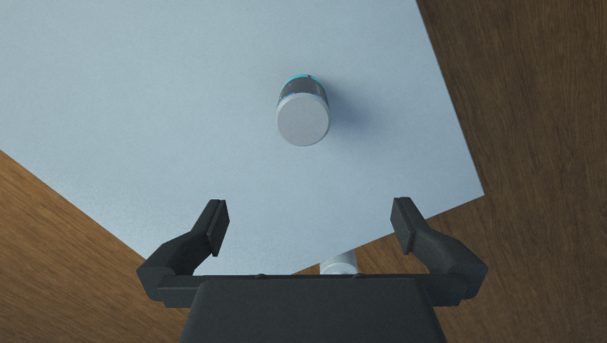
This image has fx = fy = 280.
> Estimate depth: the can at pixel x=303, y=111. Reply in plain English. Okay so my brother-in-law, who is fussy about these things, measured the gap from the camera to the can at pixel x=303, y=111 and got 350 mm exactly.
It's 350 mm away.
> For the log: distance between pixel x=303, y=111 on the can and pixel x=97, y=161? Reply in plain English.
It comes to 415 mm.
